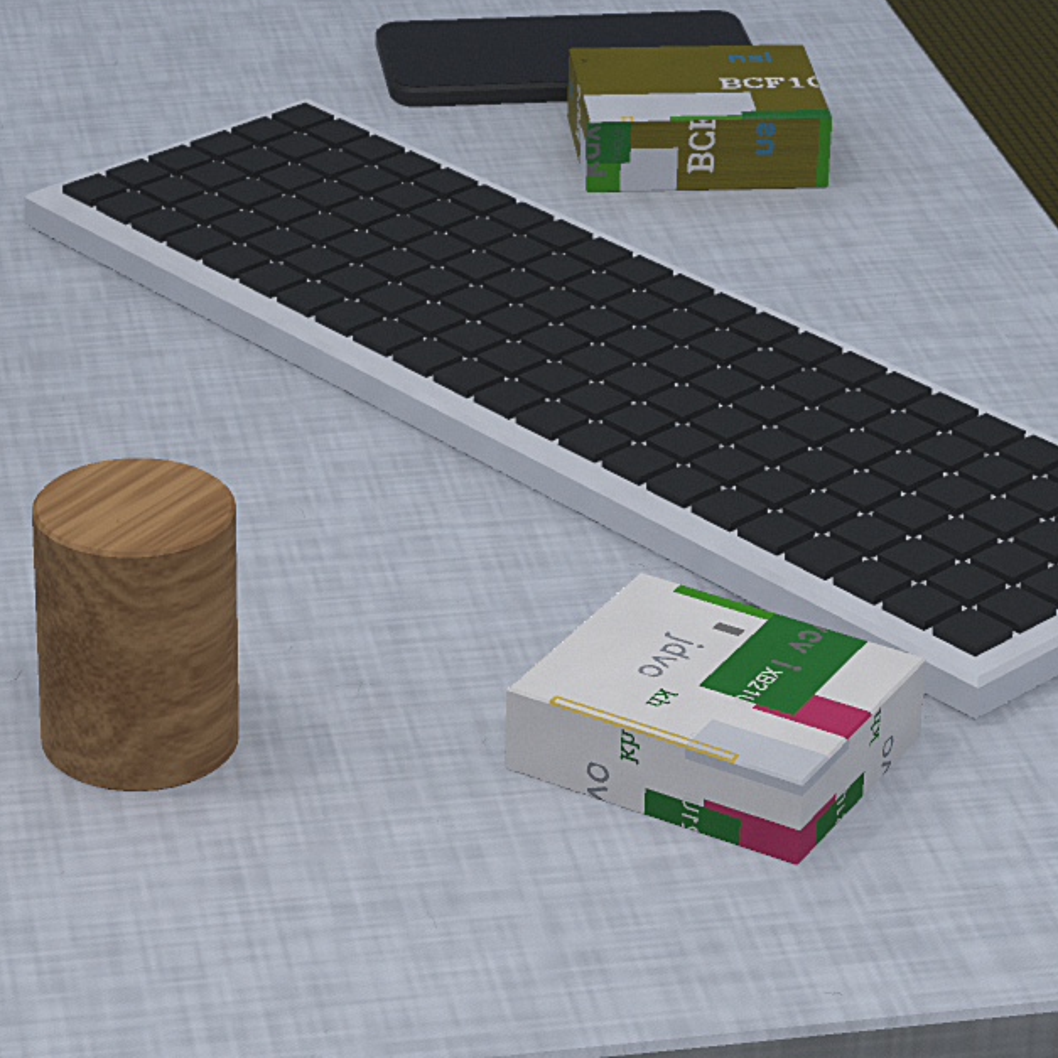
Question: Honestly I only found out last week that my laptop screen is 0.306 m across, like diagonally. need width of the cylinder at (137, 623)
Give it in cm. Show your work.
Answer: Distance from the camera ≈ 108.8 cm
Opposite edges: (38, 626), (237, 622)
Size in the image = √((237 - 38)² + (626 - 622)²) = 199 px
Focal length ≈ 4070 px
Real size = distance from the camera × size in the image / focal length = 108.8 × 199 / 4070 = 5.3 cm
